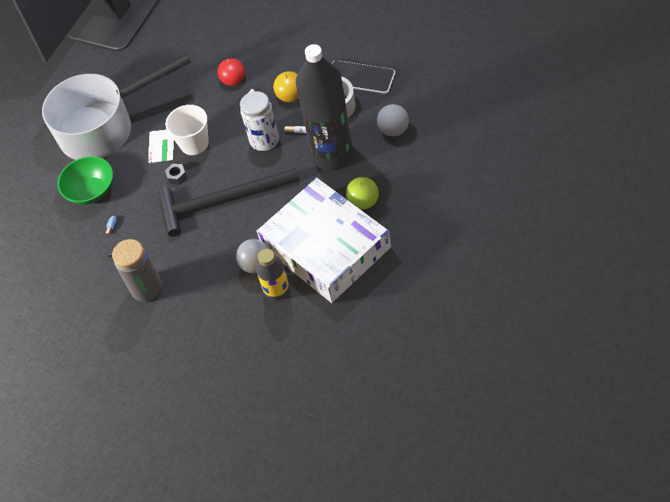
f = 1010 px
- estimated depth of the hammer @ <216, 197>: 2.06 m
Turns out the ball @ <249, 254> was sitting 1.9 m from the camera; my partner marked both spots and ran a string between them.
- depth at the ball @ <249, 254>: 1.9 m
